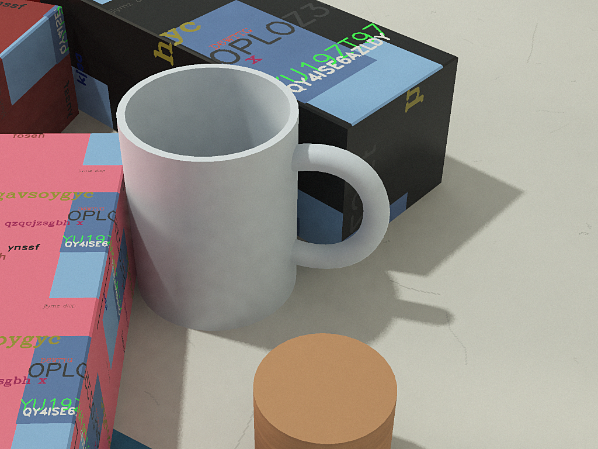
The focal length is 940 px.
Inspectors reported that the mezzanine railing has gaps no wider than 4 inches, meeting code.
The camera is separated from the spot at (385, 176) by 15.7 inches.
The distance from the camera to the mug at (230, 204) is 13 inches.
